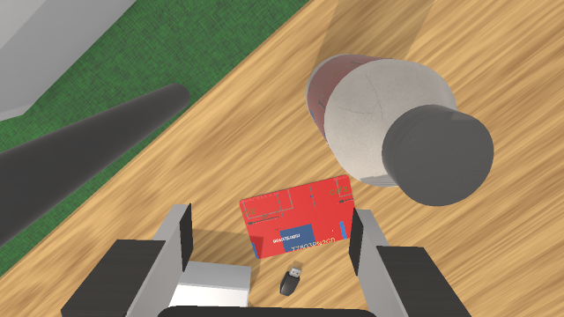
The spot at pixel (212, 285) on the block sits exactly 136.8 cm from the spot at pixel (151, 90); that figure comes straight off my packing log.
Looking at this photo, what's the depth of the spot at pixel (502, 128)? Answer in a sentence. Relative to the camera, the spot at pixel (502, 128) sits at a depth of 34.3 cm.
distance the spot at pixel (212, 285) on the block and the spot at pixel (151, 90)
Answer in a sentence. The 3D distance between the spot at pixel (212, 285) on the block and the spot at pixel (151, 90) comes to 136.8 cm.
